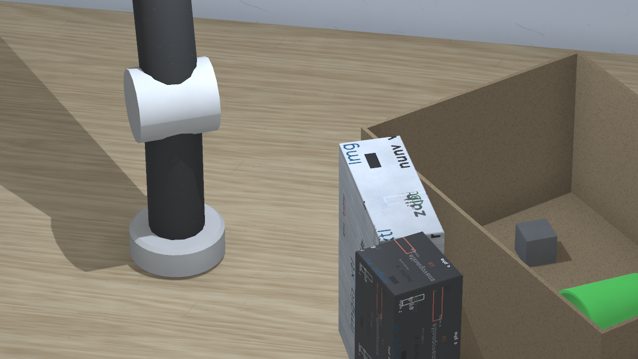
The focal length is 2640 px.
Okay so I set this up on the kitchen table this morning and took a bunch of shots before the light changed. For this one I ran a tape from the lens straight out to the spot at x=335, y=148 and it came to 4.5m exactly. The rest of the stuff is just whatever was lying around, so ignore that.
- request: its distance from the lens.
4.5m
